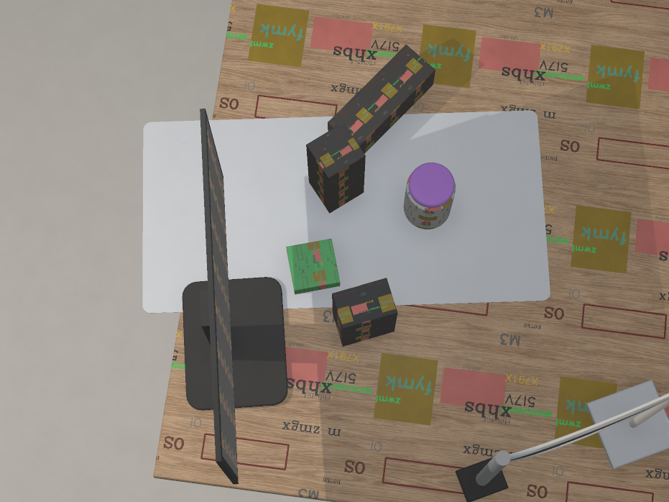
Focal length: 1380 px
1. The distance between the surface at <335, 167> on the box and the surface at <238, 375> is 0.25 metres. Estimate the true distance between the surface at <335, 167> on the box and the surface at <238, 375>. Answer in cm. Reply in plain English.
Between the surface at <335, 167> on the box and the surface at <238, 375>, the distance is 25 cm.
